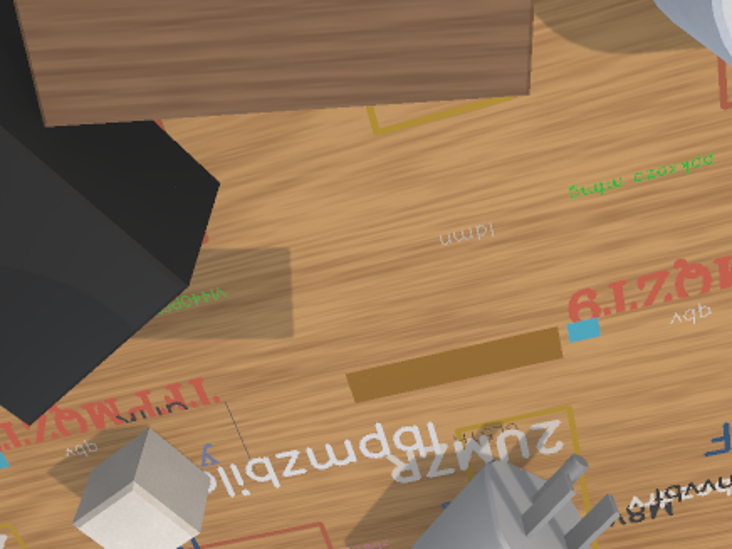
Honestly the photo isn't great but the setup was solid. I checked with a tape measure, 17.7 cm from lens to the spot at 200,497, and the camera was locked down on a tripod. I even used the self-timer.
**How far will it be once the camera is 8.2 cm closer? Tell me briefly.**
It works out to 9.5 cm.

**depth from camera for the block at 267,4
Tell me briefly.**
Depth: 10.6 cm.

